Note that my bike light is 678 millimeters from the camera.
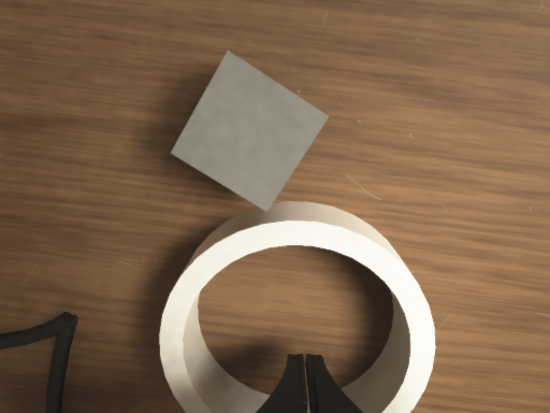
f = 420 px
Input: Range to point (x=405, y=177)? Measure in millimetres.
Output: 148
